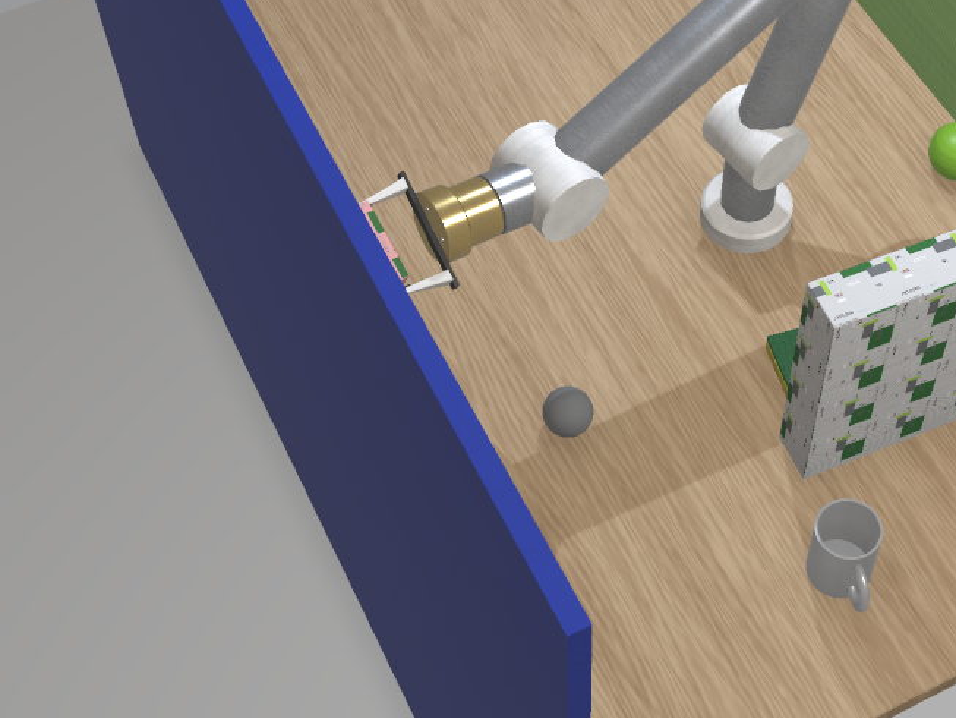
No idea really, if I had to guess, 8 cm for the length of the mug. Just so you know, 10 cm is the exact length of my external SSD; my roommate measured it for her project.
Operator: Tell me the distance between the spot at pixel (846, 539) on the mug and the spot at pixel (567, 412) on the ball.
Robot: 33 cm
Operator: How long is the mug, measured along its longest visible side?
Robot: 11 cm
